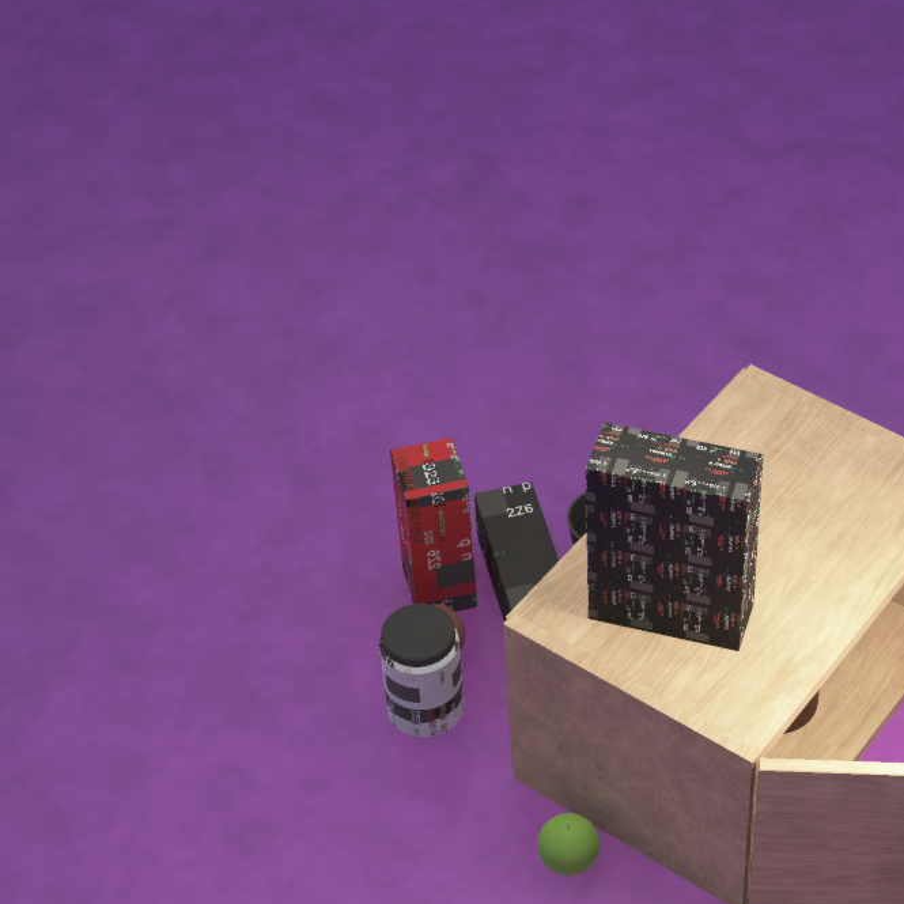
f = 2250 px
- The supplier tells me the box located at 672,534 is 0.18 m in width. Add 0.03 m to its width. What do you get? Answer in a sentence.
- That would be 0.21 m.
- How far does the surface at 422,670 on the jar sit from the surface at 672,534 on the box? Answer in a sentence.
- The vector from the surface at 672,534 on the box to the surface at 422,670 on the jar has a length of 0.44 m.
